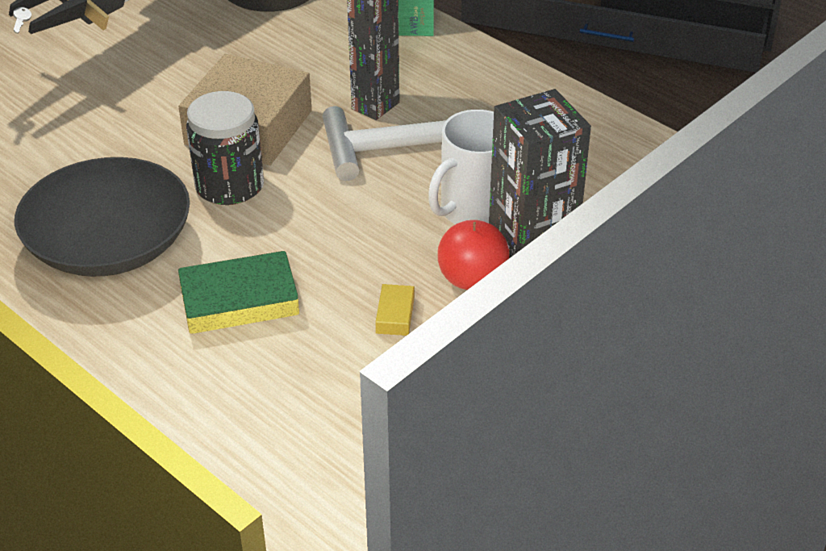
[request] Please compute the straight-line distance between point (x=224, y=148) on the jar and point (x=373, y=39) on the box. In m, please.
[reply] 0.23 metres
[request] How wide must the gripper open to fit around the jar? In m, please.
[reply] 0.08 metres
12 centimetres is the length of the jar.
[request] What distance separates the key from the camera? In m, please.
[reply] 1.44 metres
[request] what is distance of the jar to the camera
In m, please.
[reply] 1.37 metres
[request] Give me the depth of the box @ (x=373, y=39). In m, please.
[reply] 1.48 metres
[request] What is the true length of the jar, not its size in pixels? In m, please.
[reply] 0.12 metres
